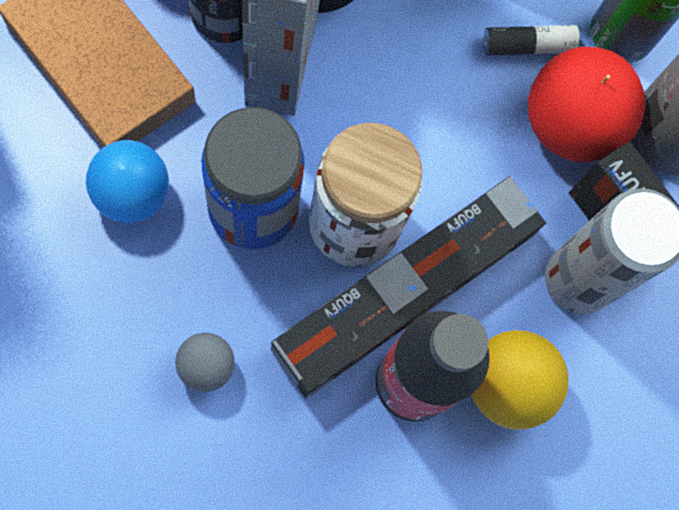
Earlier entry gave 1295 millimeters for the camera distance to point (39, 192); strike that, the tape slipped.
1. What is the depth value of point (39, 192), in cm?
71.8 cm.
